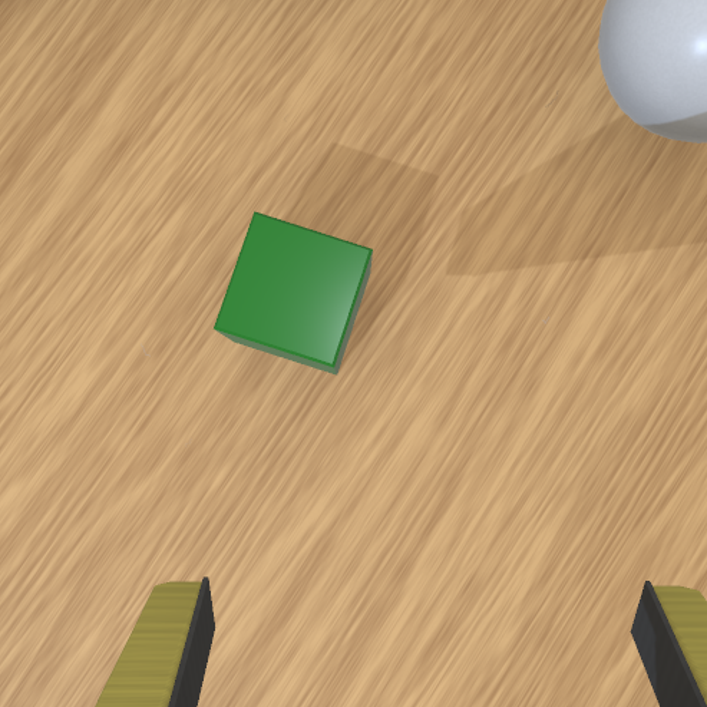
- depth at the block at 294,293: 16.8 cm
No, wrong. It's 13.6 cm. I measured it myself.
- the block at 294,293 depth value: 13.6 cm
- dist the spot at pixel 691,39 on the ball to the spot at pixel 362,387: 9.6 cm
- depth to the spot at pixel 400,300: 16.1 cm
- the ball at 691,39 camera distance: 12.7 cm
